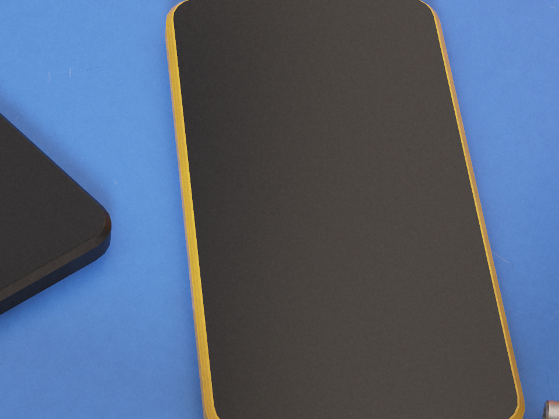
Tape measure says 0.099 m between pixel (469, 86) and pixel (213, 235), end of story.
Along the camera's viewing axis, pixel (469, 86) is 0.656 m out.
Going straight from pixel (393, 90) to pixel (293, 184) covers 0.047 m.
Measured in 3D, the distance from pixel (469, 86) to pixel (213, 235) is 0.099 m.
